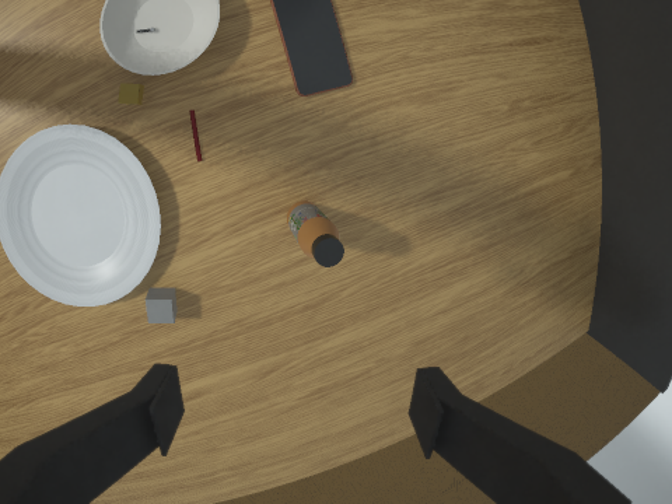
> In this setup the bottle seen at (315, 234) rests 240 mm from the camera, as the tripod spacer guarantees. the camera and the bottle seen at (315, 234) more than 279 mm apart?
no
